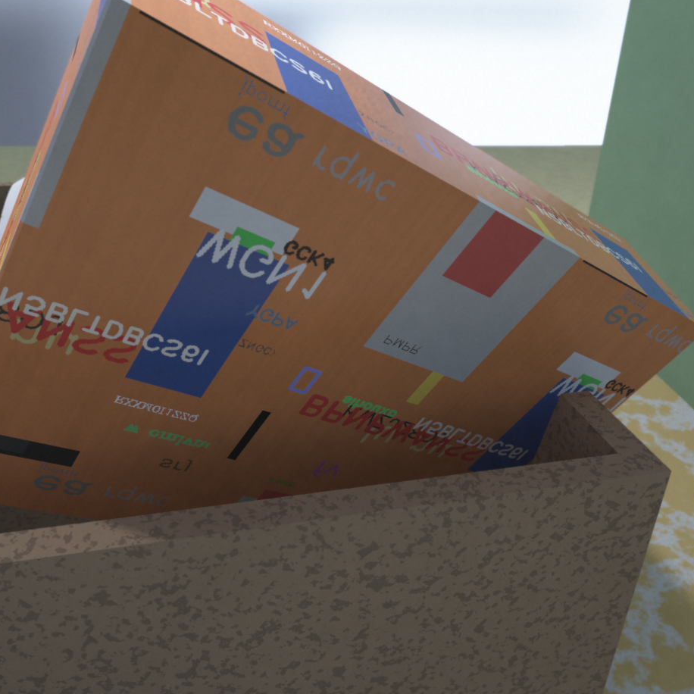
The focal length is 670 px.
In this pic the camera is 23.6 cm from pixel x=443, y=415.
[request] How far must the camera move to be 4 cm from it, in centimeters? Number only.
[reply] 19.6
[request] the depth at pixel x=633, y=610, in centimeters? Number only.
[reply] 36.7
